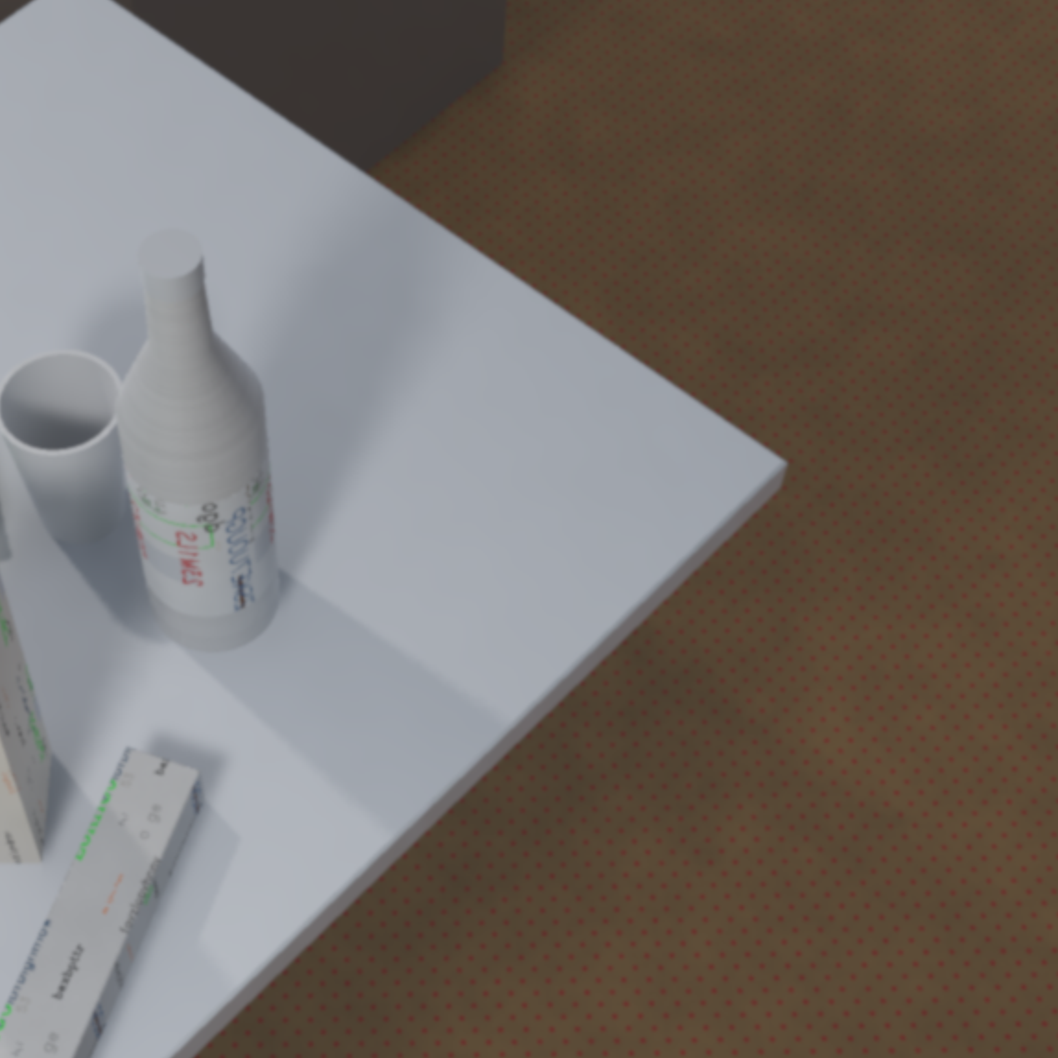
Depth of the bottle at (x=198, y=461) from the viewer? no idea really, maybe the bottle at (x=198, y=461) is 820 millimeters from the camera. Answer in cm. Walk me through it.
Real size ≈ 7.2 cm
Edge pixels: (122, 446), (266, 434)
Apparent size = √((266 - 122)² + (446 - 434)²) = 144 px
Focal length ≈ 2050 px
Depth = focal length × real size / apparent size = 2050 × 7.2 / 144 = 102.5 cm
